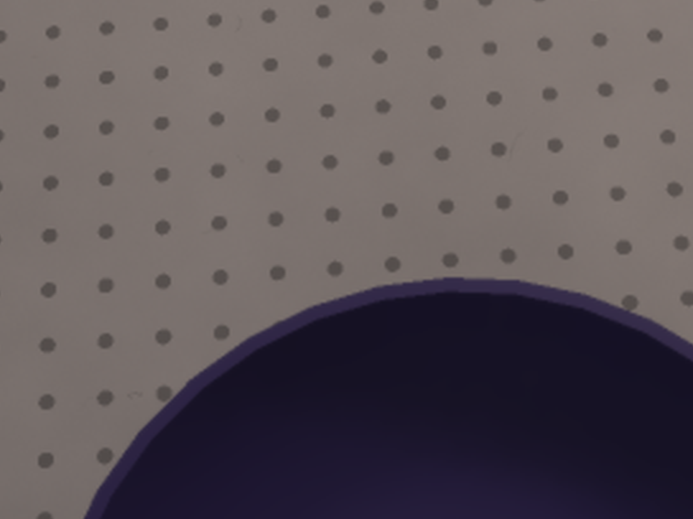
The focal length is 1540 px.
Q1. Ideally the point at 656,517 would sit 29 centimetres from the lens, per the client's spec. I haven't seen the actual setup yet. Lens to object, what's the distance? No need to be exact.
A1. 32 centimetres

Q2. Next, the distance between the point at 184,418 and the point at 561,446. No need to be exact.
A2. 8 centimetres

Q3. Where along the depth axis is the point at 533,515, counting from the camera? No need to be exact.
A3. 34 centimetres

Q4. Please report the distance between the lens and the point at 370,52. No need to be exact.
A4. 38 centimetres

